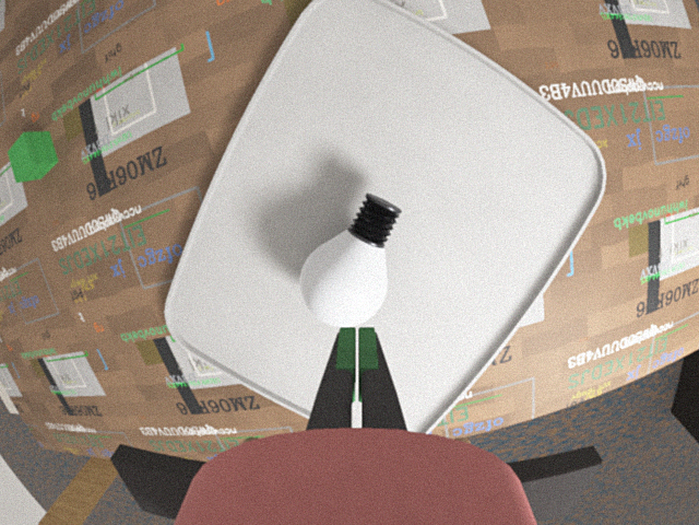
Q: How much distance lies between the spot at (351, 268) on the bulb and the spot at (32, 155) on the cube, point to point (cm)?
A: 30.3
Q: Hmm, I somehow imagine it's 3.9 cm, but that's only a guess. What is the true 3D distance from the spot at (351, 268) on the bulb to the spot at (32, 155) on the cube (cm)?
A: 30.3
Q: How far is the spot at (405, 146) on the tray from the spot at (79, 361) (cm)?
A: 41
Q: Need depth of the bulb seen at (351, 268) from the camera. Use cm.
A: 20.9
